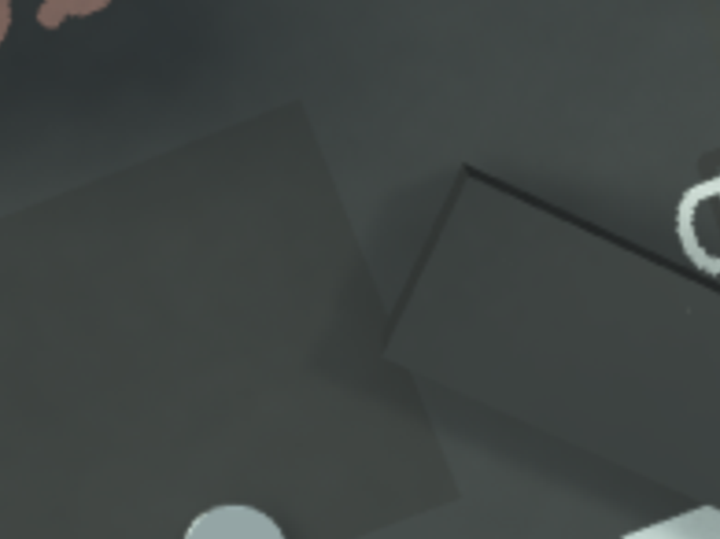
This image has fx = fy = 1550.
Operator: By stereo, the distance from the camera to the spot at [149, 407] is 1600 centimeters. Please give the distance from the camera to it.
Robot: I think there's been a mix-up: it looks like 31.9 centimeters, not 1600 centimeters.
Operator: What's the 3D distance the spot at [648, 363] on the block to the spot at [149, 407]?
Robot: 10.2 centimeters.
